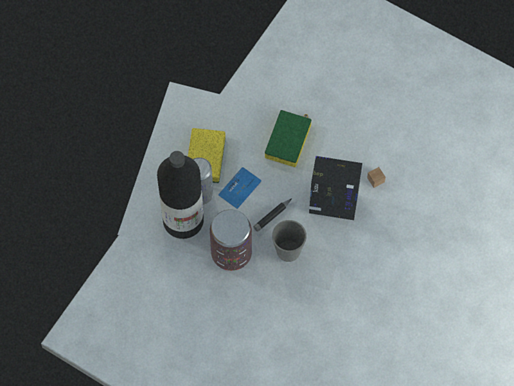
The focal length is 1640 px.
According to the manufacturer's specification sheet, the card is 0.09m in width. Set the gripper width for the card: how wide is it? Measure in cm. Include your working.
Physical size = 9.0 cm (from the question)
So the width is 9.0 cm.
